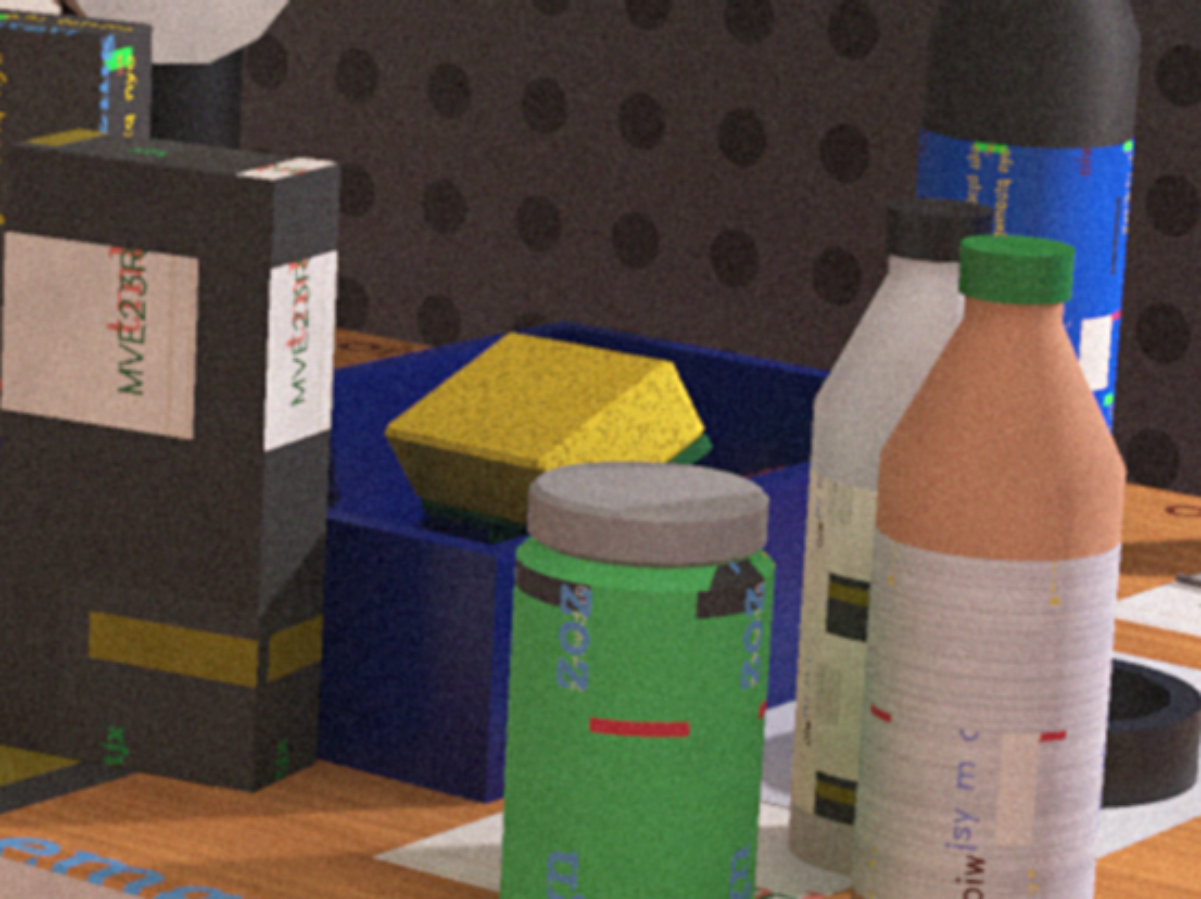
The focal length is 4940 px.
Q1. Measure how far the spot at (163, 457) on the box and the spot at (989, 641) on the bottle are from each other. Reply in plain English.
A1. The segment joining the spot at (163, 457) on the box and the spot at (989, 641) on the bottle has a length of 0.27 m.

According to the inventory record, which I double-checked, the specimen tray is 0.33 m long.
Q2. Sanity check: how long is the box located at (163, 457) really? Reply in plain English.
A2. The span of the box located at (163, 457) along its longest direction is 0.19 m.

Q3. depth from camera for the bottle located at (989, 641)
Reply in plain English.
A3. The depth of the bottle located at (989, 641) is 1.29 m.

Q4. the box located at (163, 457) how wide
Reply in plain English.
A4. The box located at (163, 457) has a width of 0.1 m.

